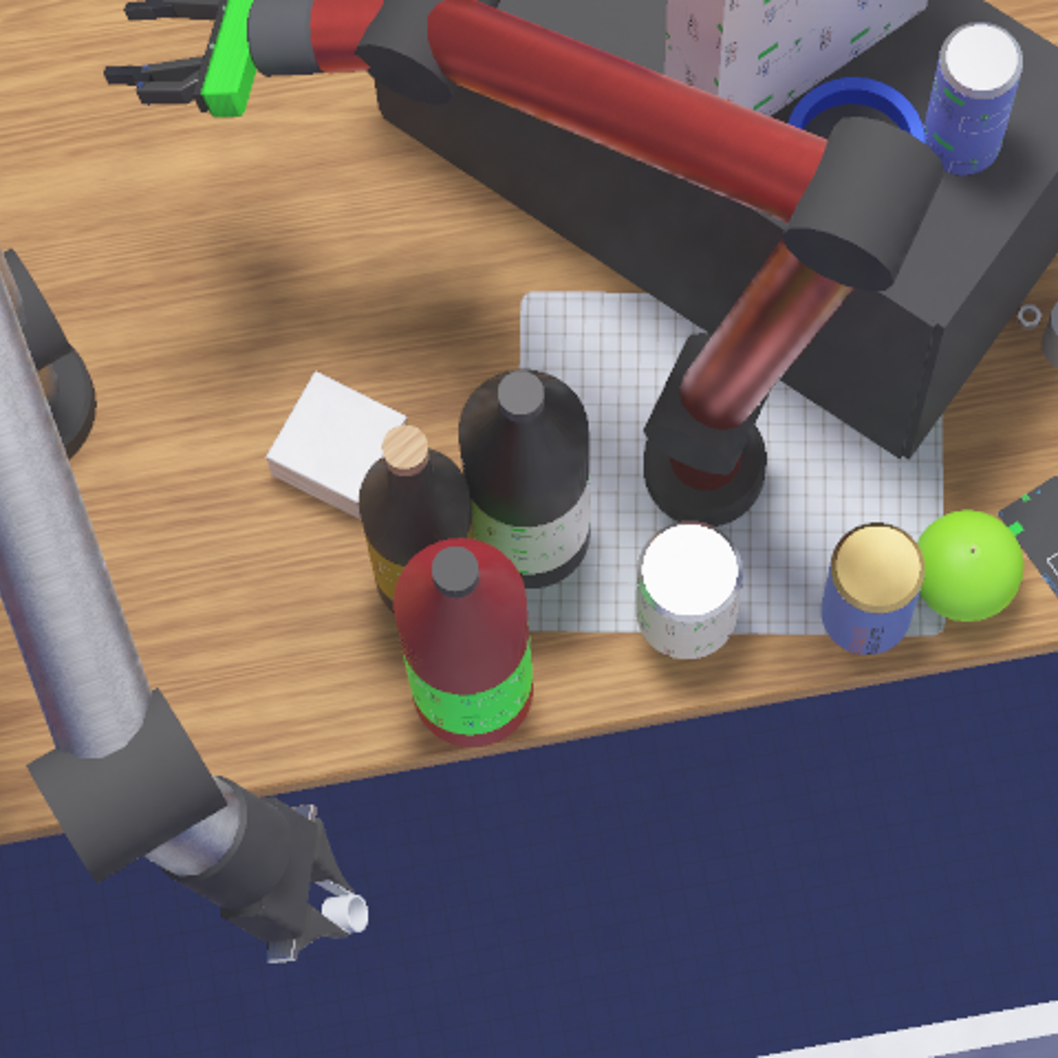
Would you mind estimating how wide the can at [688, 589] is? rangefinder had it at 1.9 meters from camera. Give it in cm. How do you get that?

Depth = 190.0 cm (your figure)
Edges: (639, 587), (740, 592)
Span in pixels = √((740 − 639)² + (592 − 587)²) = 101 px
Focal length ≈ 3500 px
True span = depth × span in pixels ÷ focal length = 190.0 × 101 ÷ 3500 = 5.5 cm
